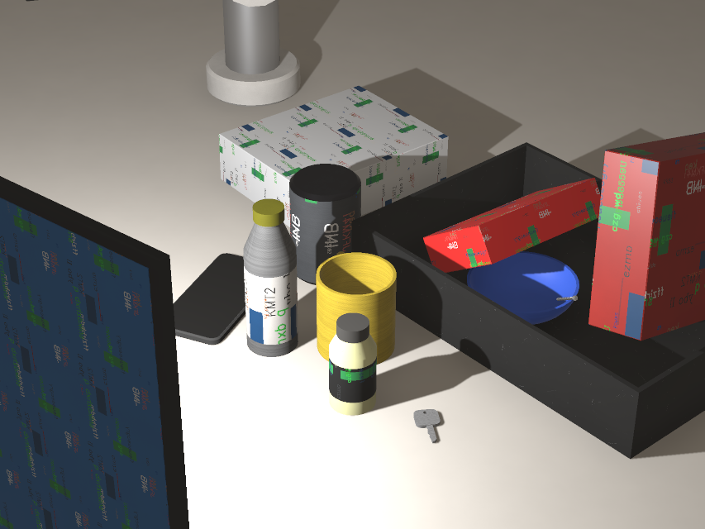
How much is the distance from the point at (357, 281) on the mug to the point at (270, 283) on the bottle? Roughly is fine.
The distance is about 0.1 m.

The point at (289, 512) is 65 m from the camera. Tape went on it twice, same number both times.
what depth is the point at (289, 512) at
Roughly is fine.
65 m can't be right. It looks like about 1.3 m.

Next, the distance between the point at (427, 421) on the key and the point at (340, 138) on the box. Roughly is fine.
I get 0.5 m.

